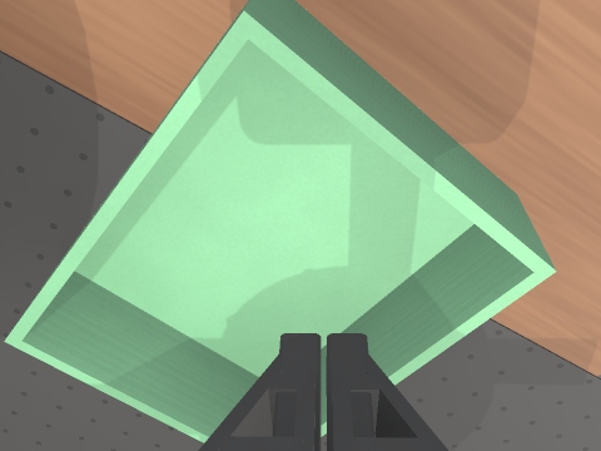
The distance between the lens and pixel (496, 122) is 123 millimetres.
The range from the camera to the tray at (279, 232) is 139 millimetres.
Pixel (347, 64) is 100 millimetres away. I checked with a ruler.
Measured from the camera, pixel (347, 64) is 100 millimetres away.
